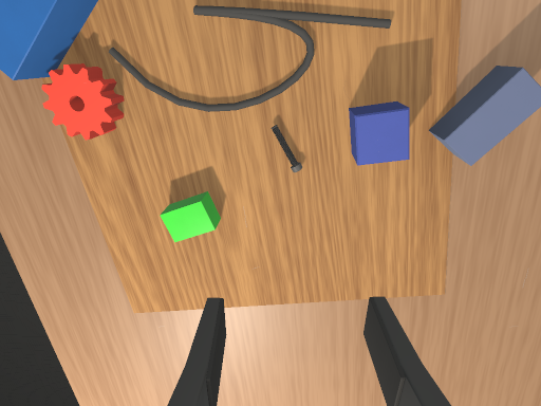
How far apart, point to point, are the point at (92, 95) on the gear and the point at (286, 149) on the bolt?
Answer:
About 158 mm.
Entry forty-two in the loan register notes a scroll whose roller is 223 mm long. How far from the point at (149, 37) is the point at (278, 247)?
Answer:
About 210 mm.
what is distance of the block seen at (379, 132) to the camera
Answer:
About 239 mm.
